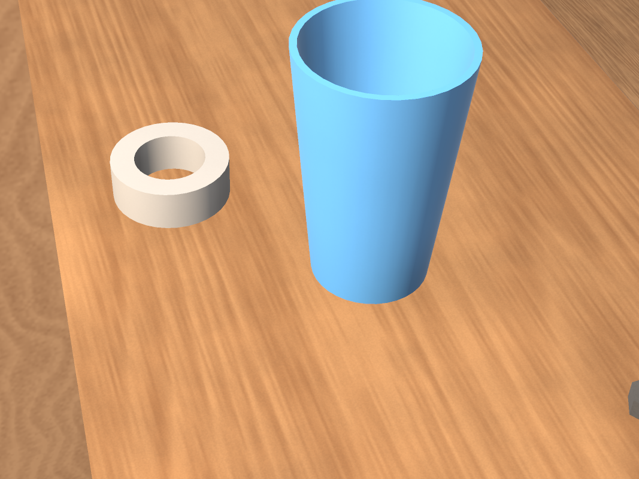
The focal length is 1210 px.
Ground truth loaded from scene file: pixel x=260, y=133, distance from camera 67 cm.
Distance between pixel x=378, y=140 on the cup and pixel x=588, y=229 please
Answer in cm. roughly 16.9 centimetres
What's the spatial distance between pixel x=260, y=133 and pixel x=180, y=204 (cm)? roughly 8.9 centimetres
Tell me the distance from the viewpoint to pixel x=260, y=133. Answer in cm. 67 centimetres
